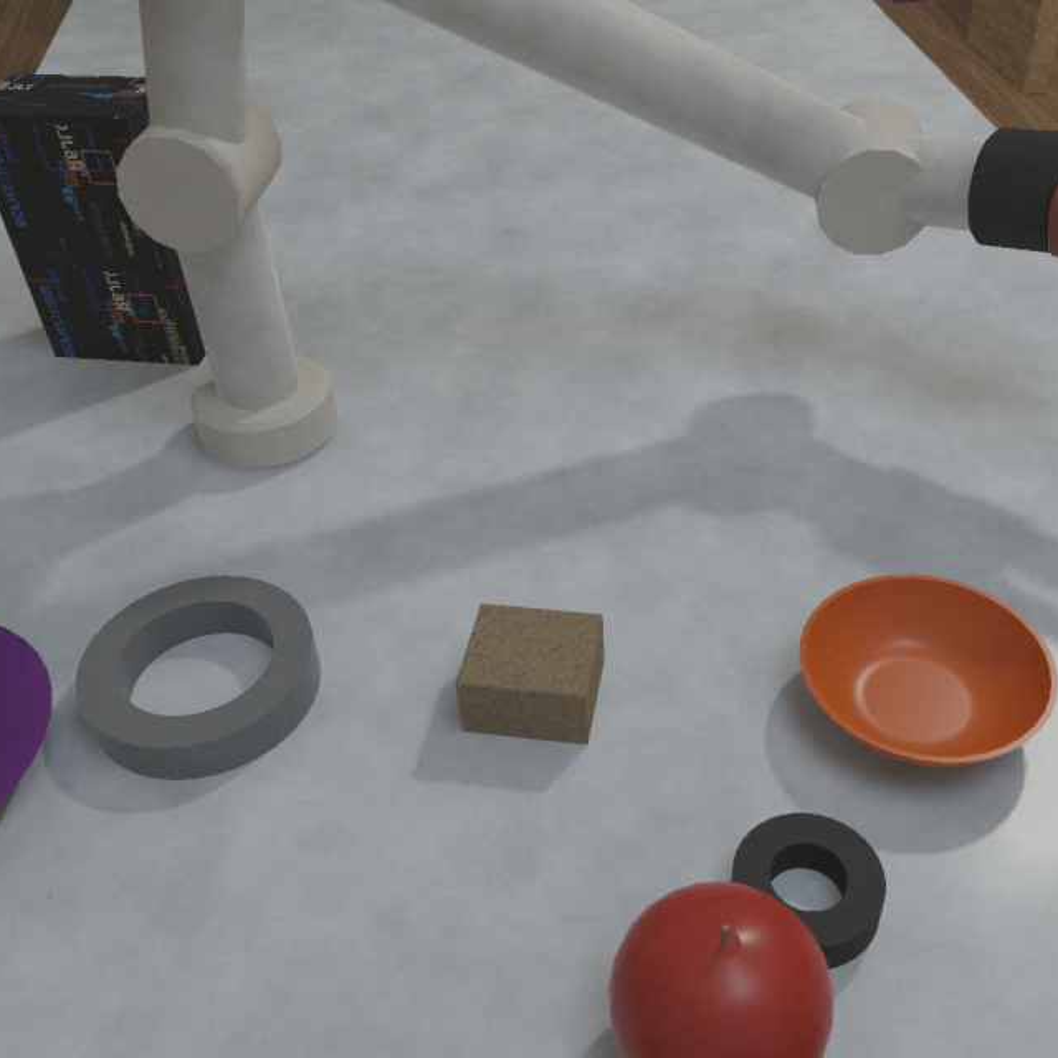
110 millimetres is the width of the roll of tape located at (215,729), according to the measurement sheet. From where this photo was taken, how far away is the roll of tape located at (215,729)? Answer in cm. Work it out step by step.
Real size ≈ 11.0 cm (from the question)
Edges: (85, 716), (314, 639)
Size in the image = √((314 - 85)² + (716 - 639)²) = 242 px
Focal length ≈ 1210 px
Distance from the camera = focal length × real size / size in the image = 1210 × 11.0 / 242 = 55.0 cm
